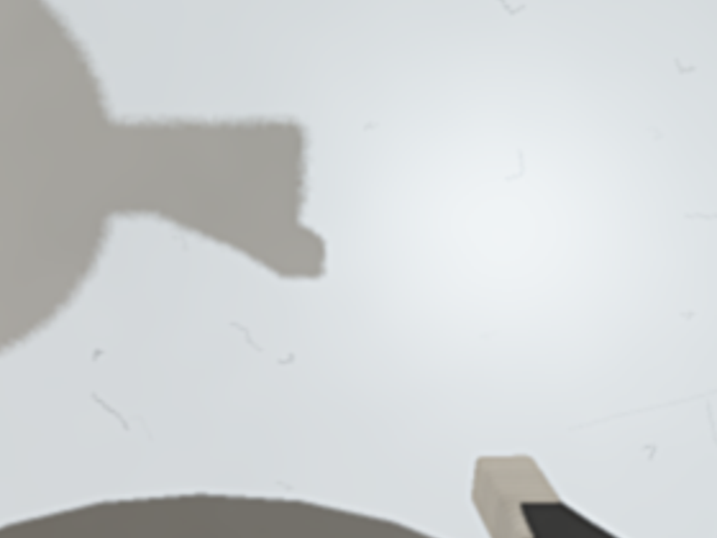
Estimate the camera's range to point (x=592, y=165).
around 8.1 inches
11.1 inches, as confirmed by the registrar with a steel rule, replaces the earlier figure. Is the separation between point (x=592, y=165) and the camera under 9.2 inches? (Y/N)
N
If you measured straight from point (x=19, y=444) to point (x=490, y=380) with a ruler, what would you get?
around 5.9 inches
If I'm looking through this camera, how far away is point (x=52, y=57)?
around 9.5 inches
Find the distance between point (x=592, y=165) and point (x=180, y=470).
around 6.1 inches
